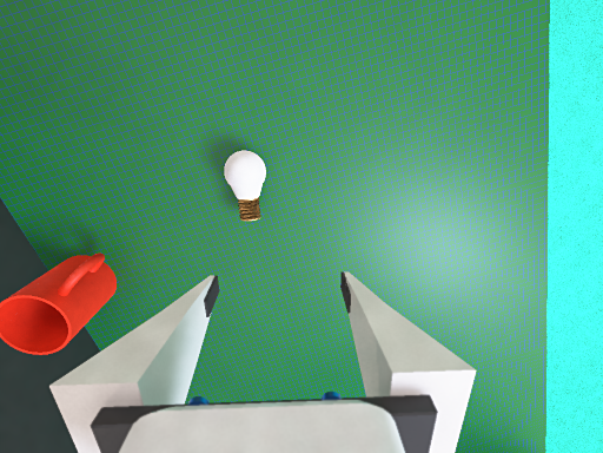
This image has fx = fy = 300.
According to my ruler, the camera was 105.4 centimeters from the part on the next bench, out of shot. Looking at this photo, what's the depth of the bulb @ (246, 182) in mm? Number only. 319
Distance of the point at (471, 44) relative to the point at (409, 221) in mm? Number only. 213
